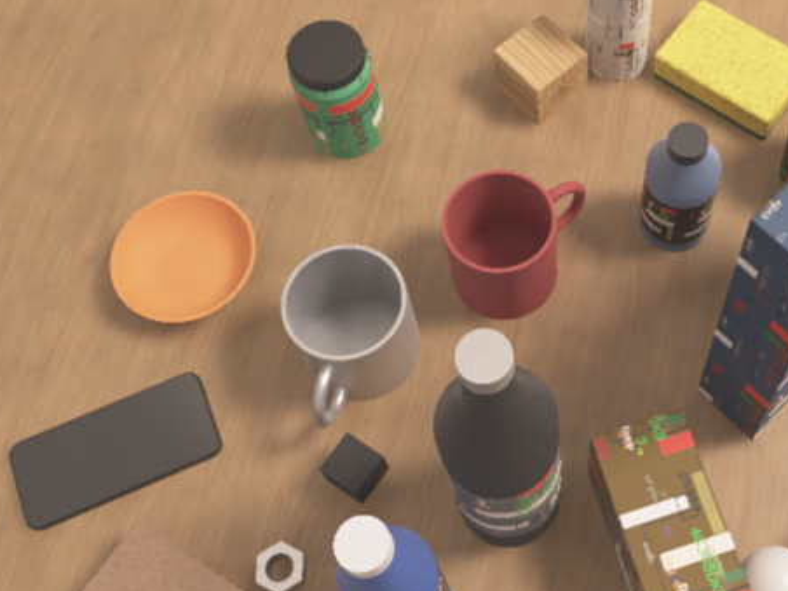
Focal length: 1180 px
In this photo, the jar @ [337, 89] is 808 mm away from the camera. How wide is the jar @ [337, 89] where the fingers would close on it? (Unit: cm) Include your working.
Depth ≈ 80.8 cm (your figure)
Edge pixels: (299, 101), (374, 76)
Size in the image = √((374 − 299)² + (101 − 76)²) = 79 px
Real size = depth × size in the image / focal length = 80.8 × 79 / 1180 = 5.4 cm
